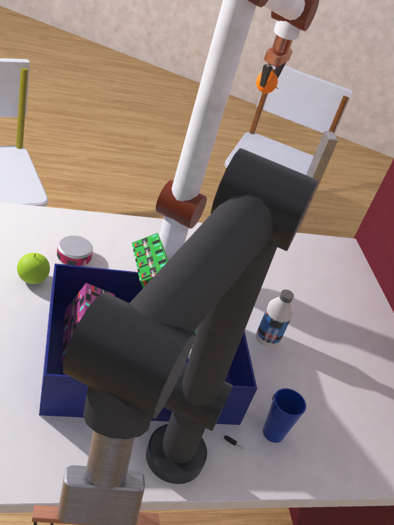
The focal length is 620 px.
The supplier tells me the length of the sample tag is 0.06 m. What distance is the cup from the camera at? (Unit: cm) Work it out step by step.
True size ≈ 11.5 cm
Opposite edges: (275, 442), (294, 390)
Size in the image = sqrt((294 - 275)^2 + (442 - 390)^2) = 55 px
Distance from the camera = focal length * true size / size in the image = 620 * 11.5 / 55 = 129.6 cm
